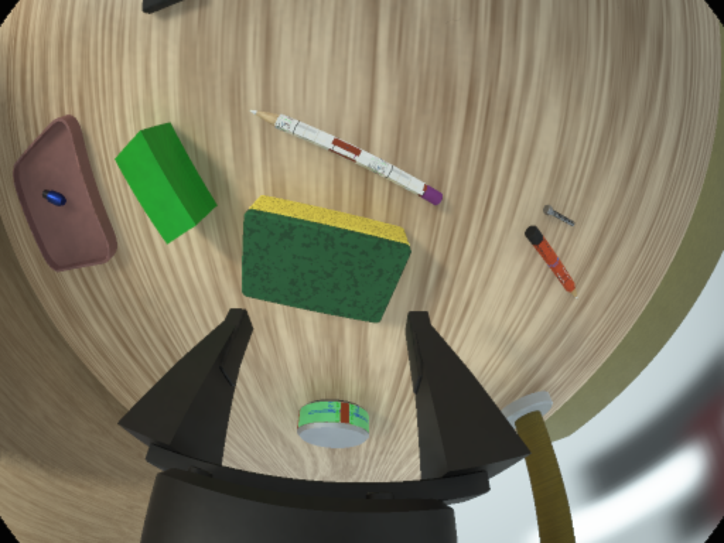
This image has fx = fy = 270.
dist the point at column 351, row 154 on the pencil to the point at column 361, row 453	47.4 cm
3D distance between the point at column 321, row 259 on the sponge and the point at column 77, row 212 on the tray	22.4 cm
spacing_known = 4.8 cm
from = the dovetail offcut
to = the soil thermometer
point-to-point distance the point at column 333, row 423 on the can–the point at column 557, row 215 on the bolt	27.5 cm
